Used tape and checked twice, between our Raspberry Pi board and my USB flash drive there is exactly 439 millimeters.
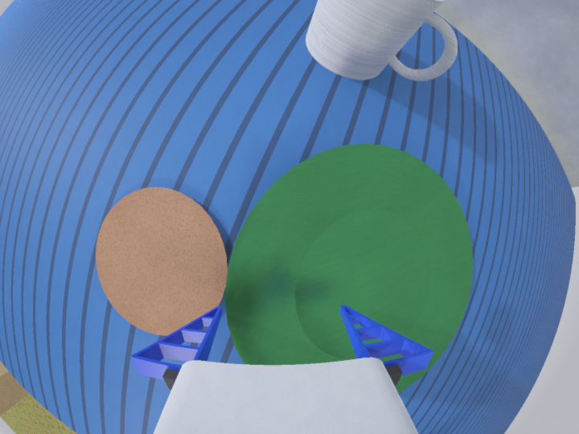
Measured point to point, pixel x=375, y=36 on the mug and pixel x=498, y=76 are 345 millimeters apart.
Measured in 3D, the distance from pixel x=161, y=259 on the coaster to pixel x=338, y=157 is 134 millimeters.
